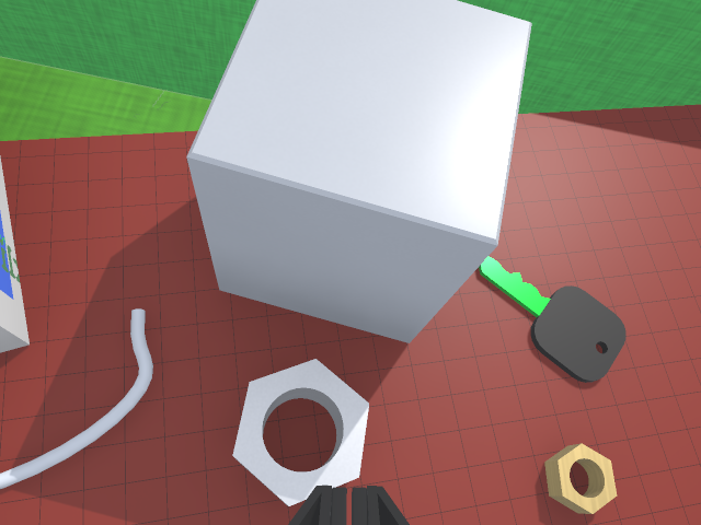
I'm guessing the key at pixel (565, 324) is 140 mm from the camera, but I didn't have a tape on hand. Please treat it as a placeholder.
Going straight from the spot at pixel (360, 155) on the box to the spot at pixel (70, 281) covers 107 mm.
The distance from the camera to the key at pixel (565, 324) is 180 mm.
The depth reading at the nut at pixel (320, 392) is 148 mm.
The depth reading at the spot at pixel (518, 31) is 127 mm.
